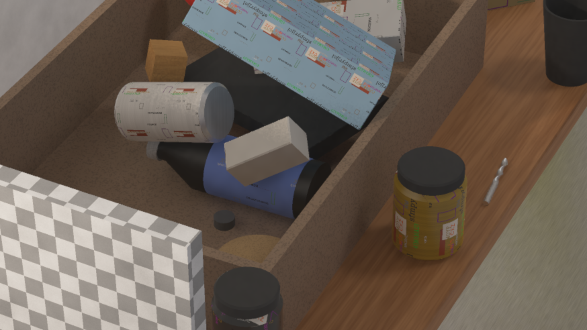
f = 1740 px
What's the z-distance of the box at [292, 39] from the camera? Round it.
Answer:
1.8 meters
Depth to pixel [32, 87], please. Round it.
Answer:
1.9 meters
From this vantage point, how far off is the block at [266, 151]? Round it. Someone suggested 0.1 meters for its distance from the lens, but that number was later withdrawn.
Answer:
1.8 meters
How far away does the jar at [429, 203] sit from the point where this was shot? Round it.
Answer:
1.8 meters
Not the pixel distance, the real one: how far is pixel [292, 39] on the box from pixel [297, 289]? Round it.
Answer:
0.3 meters
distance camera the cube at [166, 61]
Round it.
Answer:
2 meters
